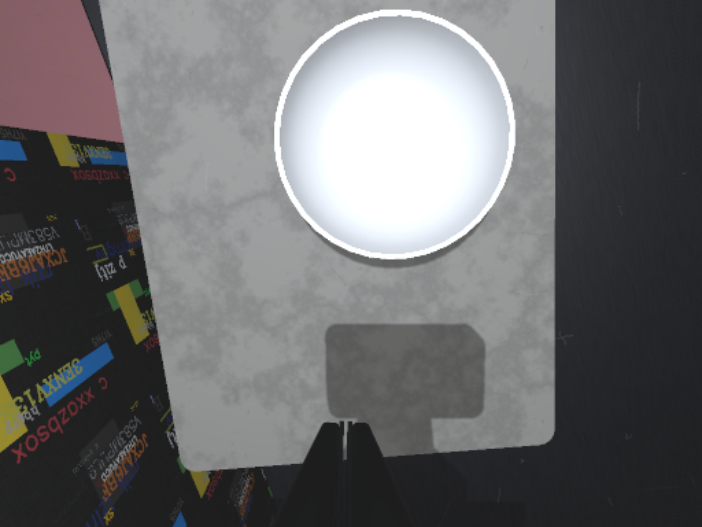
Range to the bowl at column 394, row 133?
298 millimeters
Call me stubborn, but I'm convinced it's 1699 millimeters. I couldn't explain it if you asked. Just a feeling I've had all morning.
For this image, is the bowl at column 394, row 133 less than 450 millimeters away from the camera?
yes
